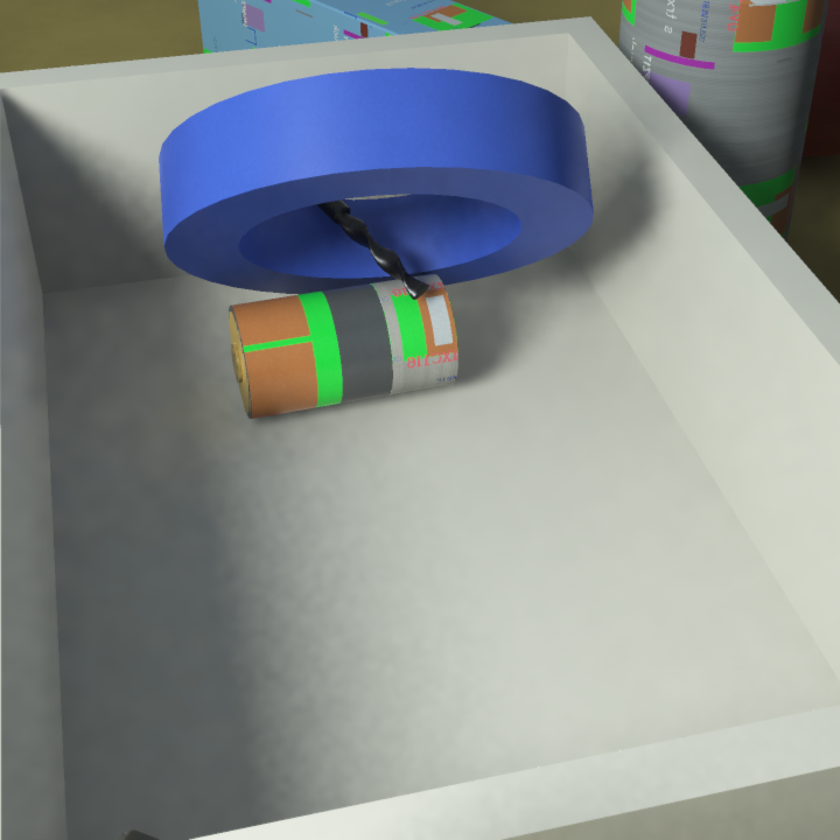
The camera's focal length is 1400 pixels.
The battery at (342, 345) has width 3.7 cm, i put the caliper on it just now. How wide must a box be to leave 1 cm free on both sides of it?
That would be 5.7 cm.
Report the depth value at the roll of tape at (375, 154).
That's 37.1 cm.
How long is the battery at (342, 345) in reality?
7.3 cm end to end.
